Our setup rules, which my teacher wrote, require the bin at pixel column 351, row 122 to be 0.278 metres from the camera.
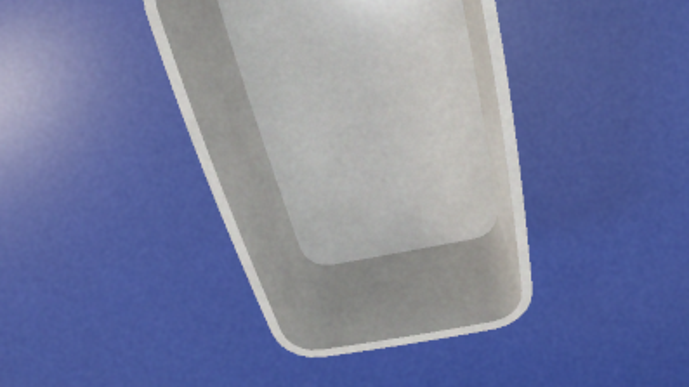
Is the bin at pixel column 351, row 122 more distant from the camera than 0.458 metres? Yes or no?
no
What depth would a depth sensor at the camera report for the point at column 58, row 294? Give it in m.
0.392 metres from the camera.
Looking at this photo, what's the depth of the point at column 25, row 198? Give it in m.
Its depth is about 0.354 metres.
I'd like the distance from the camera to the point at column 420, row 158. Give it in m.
About 0.32 metres.
